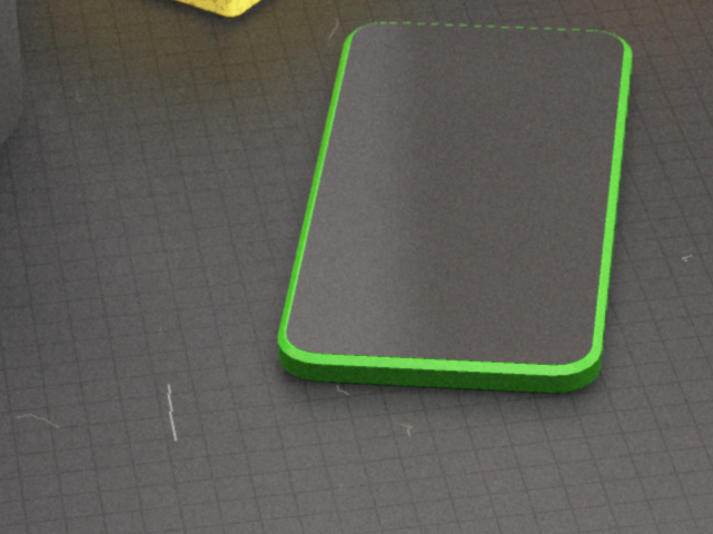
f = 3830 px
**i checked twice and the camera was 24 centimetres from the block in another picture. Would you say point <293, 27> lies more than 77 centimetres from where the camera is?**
yes

